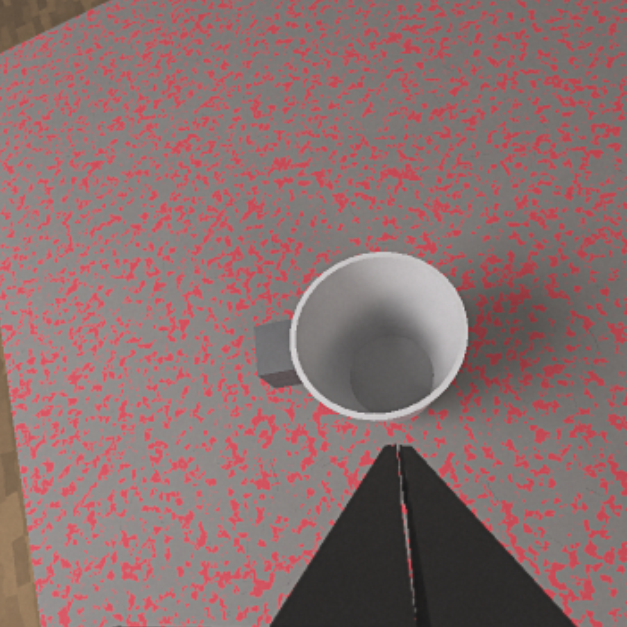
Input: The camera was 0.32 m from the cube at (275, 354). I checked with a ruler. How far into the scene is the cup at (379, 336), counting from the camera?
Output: Approx. 0.339 m.
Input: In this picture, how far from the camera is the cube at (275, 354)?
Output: 0.32 m.
